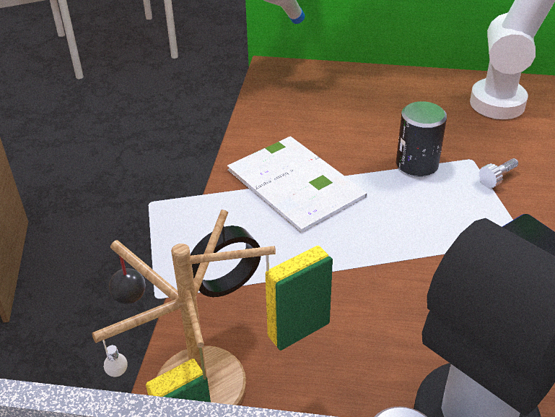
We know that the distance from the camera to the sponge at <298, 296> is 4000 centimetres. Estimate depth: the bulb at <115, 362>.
73.5 centimetres

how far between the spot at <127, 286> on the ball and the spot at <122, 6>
258.1 centimetres

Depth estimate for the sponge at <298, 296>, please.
About 73.3 centimetres, going by the photo. Is 4000 centimetres a typo?

